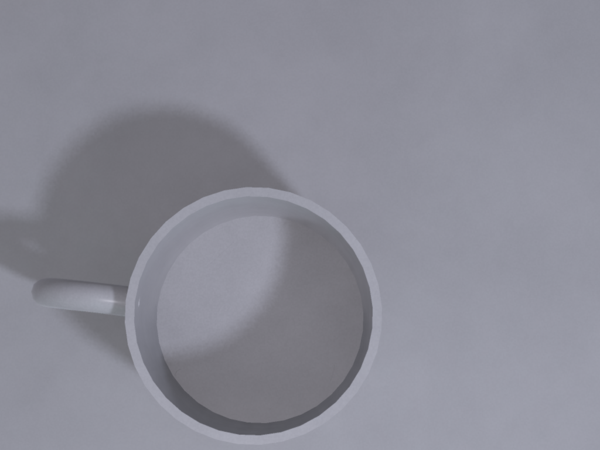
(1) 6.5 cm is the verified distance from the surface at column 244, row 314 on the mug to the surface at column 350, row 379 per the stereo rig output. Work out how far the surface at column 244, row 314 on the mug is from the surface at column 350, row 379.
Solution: 6.5 cm
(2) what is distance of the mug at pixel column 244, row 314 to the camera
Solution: around 53.1 cm
